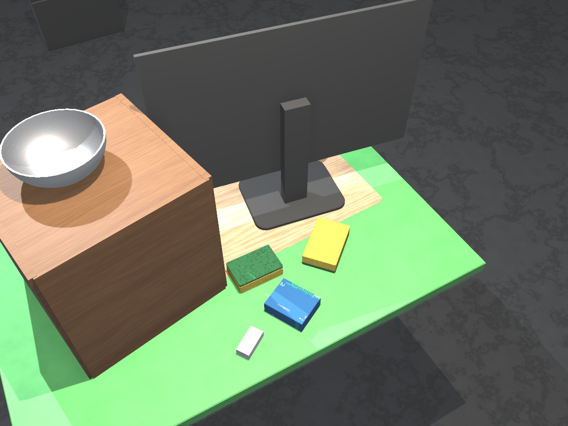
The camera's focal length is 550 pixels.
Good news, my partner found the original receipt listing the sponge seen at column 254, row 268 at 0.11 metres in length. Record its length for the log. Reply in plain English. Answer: It's 0.11 metres long.
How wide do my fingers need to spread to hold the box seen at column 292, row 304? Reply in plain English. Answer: 0.096 metres
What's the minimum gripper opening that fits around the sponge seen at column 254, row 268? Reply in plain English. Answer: 0.073 metres wide.
